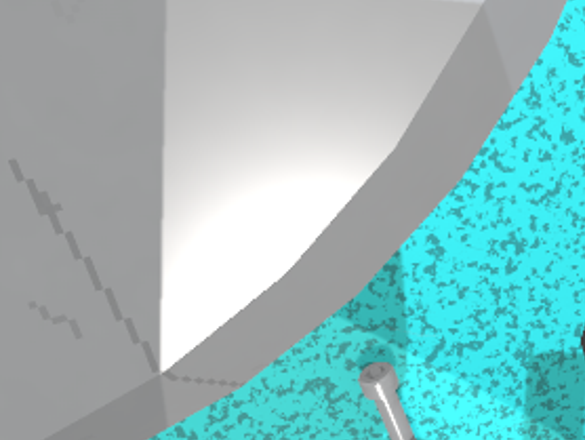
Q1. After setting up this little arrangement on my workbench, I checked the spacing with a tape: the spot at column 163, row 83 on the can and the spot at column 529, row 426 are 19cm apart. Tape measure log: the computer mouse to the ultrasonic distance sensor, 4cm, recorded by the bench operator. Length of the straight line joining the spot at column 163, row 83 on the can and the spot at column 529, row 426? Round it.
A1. 19cm

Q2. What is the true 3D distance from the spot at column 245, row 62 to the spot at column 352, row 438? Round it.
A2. 18cm

